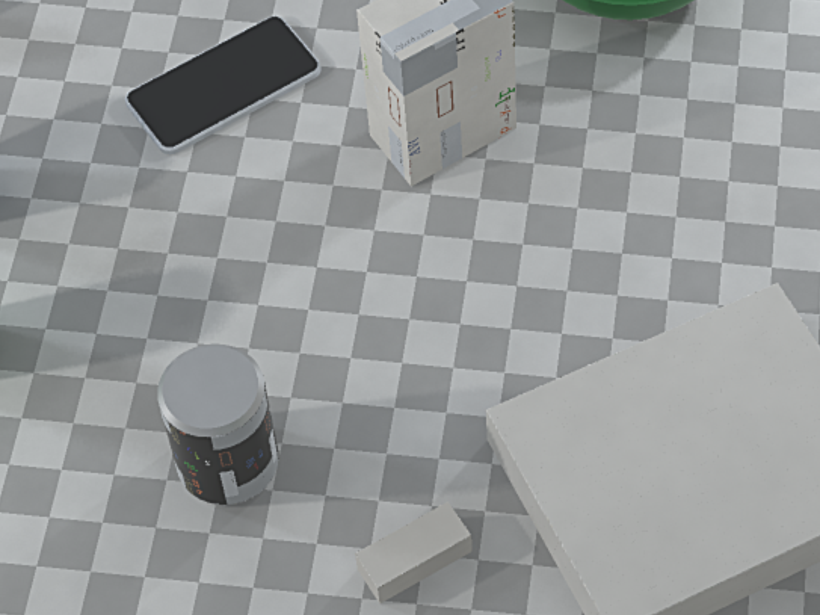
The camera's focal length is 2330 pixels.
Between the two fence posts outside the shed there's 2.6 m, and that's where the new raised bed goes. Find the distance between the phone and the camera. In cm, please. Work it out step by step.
Real size ≈ 14.8 cm
Endpoints: (143, 127), (301, 41)
Size in the image = sqrt((301 - 143)^2 + (127 - 41)^2) = 180 px
Distance = focal length * real size / size in the image = 2330 * 14.8 / 180 = 191.6 cm
